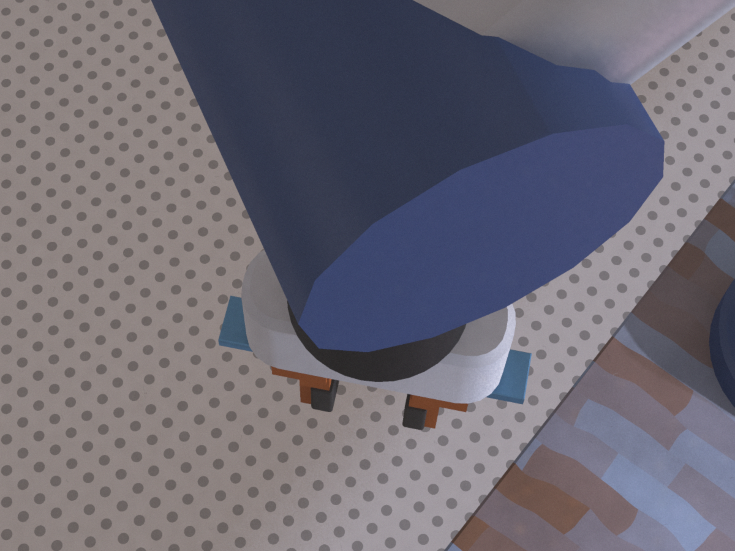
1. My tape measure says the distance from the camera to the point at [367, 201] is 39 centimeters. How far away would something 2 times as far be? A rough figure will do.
78 centimeters
